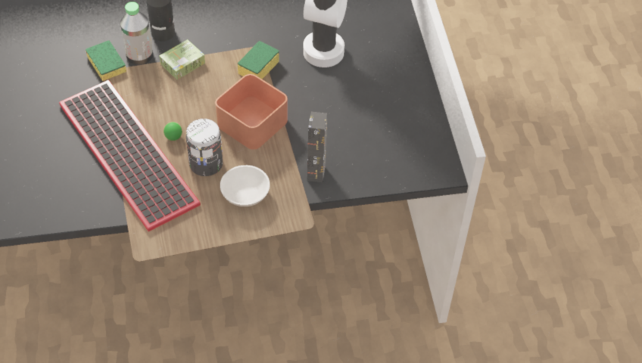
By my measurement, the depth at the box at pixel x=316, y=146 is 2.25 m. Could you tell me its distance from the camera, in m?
2.25 m
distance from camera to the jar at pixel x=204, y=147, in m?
~2.27 m
